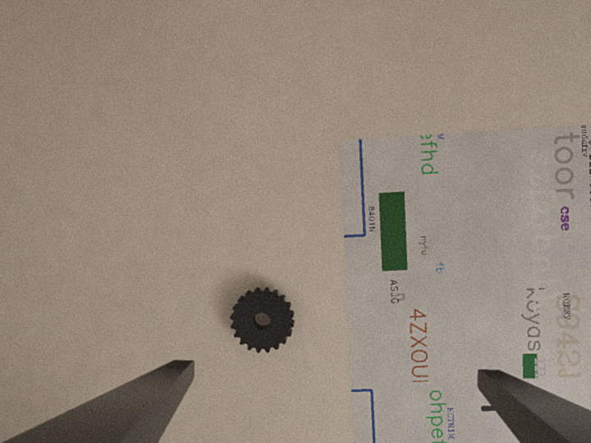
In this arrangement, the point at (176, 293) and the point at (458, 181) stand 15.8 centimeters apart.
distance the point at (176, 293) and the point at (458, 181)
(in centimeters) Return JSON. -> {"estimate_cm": 15.8}
